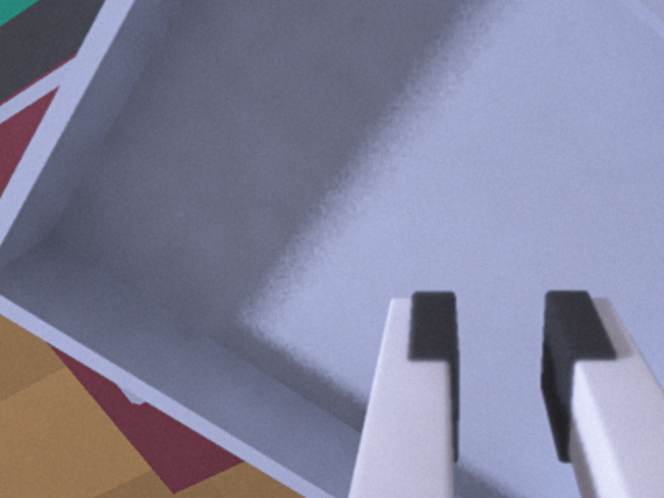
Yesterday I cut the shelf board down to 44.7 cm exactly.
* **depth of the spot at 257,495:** 20.5 cm
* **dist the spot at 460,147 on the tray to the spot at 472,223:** 1.8 cm
